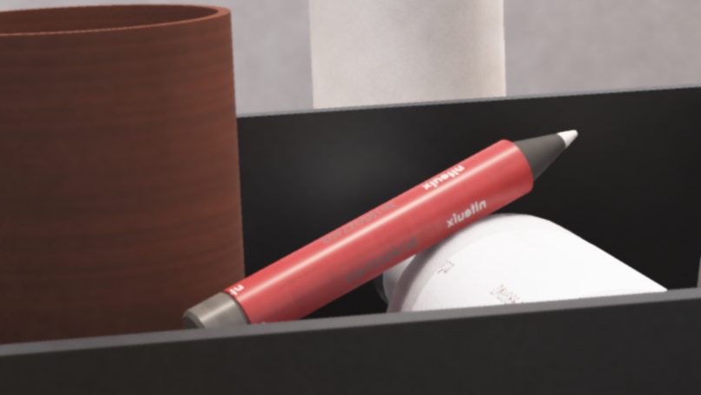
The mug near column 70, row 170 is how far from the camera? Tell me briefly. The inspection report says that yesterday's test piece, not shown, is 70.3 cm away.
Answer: Roughly 53.4 cm.
